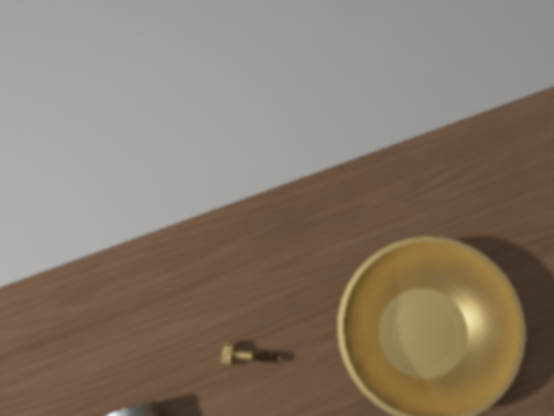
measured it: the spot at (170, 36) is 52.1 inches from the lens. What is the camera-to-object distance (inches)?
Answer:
52.1 inches
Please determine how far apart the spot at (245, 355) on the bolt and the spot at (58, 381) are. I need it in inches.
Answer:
4.8 inches
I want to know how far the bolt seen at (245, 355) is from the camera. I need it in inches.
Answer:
12.5 inches
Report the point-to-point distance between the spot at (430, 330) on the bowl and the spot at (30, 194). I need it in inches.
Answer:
44.3 inches
